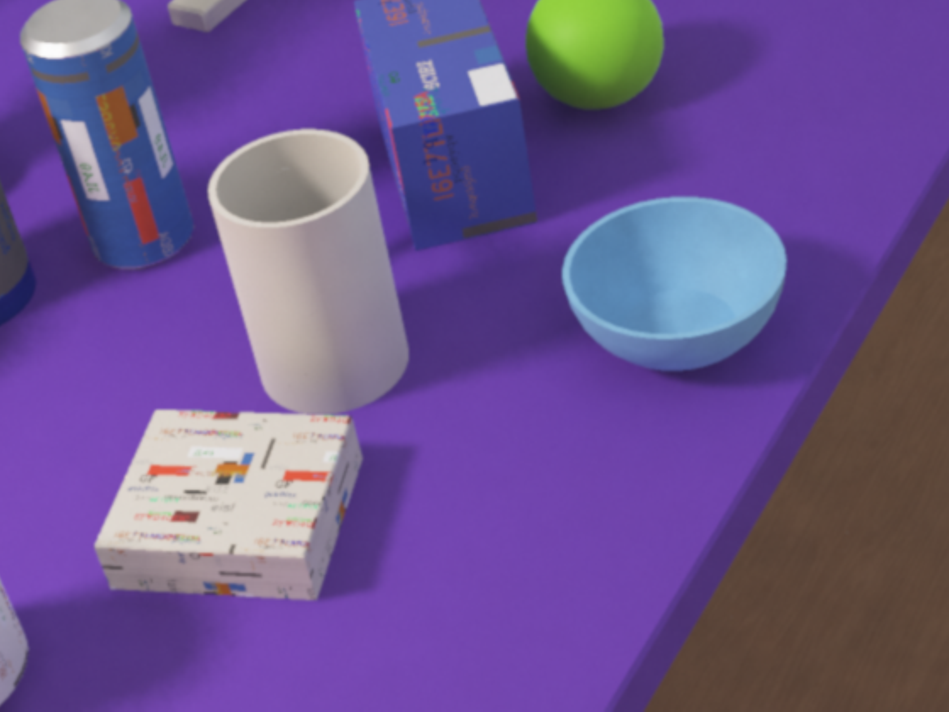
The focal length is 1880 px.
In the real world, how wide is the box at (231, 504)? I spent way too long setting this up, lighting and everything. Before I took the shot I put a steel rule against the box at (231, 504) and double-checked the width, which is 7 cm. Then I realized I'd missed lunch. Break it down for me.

Physical size ≈ 7.0 cm (from the question)
No estimate is needed, so the answer is 7.0 cm.
